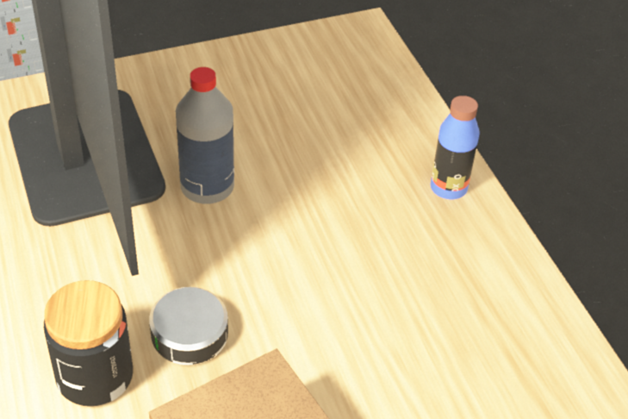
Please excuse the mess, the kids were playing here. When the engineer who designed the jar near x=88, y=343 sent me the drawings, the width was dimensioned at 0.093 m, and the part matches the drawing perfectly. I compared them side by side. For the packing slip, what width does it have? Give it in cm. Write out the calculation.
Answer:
True size ≈ 9.3 cm (given)
So the width is 9.3 cm.
